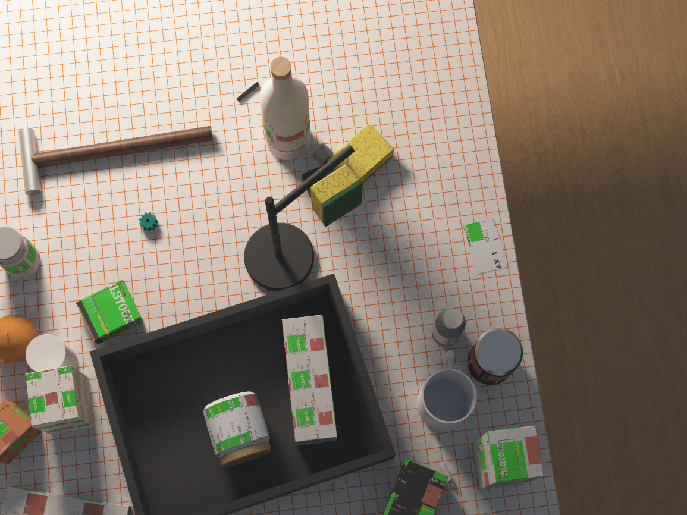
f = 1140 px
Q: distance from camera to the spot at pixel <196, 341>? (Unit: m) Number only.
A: 1.86
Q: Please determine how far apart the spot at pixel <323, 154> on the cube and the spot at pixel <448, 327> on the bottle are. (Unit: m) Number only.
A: 0.38
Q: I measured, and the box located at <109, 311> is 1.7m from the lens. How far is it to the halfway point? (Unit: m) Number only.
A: 0.85
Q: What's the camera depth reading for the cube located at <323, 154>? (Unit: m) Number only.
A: 1.77
